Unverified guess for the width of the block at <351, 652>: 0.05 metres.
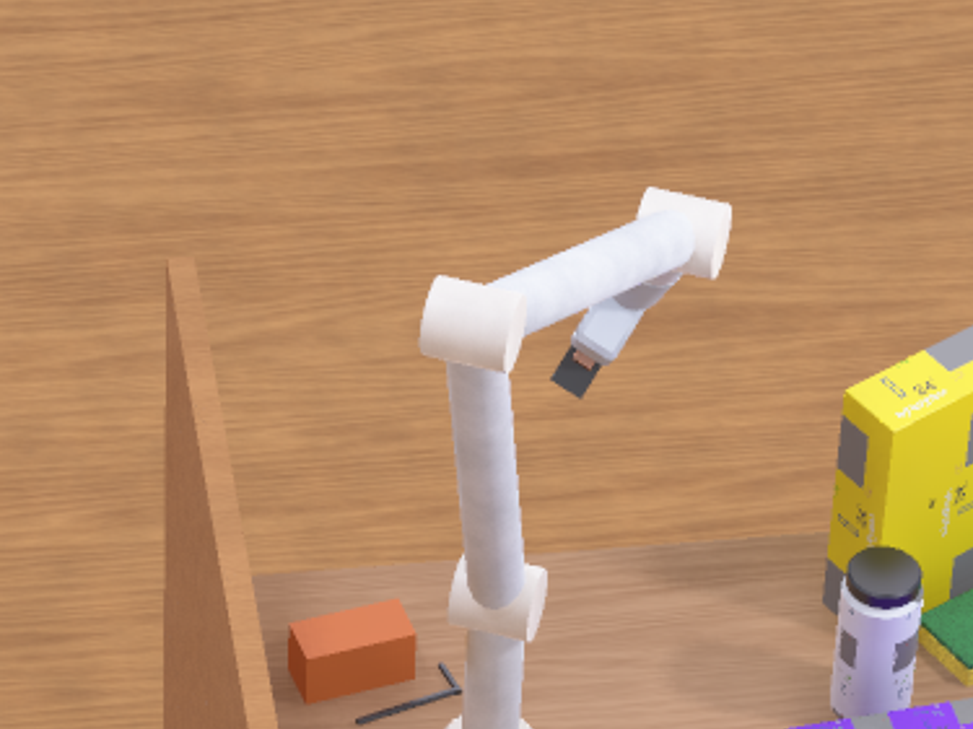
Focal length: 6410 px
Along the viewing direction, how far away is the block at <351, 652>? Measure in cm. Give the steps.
Real size ~ 6.2 cm
Opposite edges: (343, 610), (361, 691)
Size in pixels = sqrt((361 - 343)**2 + (691 - 610)**2) = 83 px
Distance from the camera = focal length * real size / size in pixels = 6410 * 6.2 / 83 = 478.8 cm
